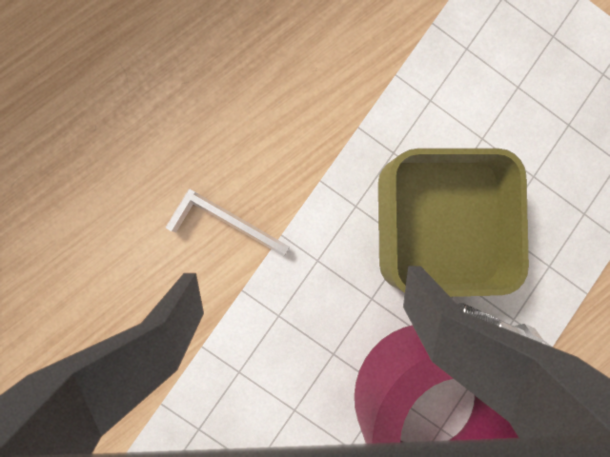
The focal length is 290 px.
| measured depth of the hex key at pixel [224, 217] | 20 centimeters |
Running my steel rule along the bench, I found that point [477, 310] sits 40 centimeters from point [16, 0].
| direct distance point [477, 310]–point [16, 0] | 40 centimeters |
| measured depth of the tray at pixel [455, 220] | 21 centimeters |
